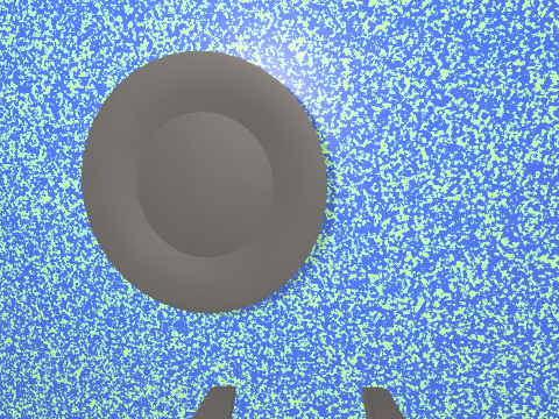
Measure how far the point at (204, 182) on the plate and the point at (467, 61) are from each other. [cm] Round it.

27 cm

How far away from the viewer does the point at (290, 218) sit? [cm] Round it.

37 cm

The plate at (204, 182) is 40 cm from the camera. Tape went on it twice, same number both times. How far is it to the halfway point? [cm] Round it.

20 cm

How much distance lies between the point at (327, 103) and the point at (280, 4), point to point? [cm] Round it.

10 cm

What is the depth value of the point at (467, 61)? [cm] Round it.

33 cm

